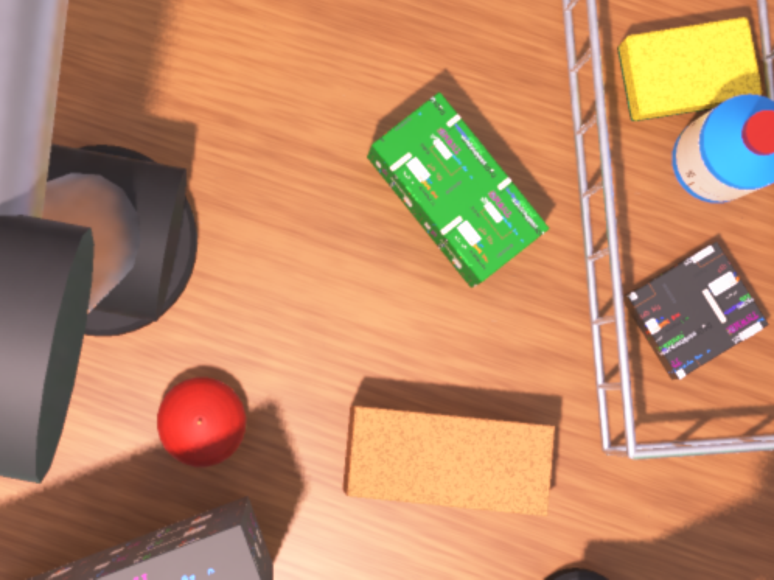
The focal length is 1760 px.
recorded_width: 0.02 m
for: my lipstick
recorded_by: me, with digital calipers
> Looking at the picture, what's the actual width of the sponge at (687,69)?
0.06 m
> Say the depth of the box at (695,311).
1.31 m
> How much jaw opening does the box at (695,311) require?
0.08 m
